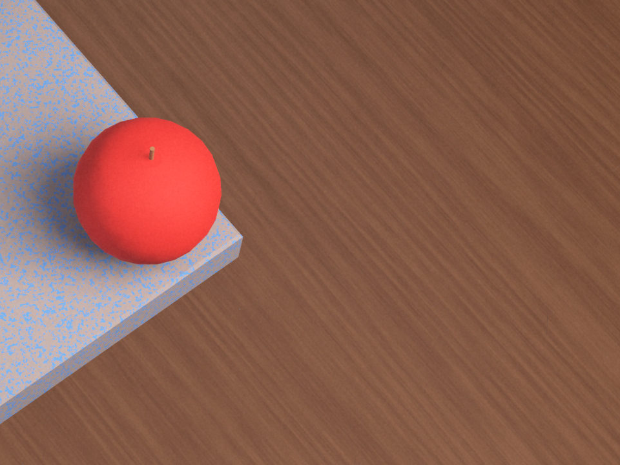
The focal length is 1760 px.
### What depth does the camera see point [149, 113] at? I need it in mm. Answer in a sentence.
The range from the camera to point [149, 113] is 2087 mm.

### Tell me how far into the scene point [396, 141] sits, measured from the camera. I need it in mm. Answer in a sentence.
The depth of point [396, 141] is 2117 mm.

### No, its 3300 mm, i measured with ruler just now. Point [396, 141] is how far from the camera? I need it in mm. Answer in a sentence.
Along the camera's viewing axis, point [396, 141] is 3300 mm out.

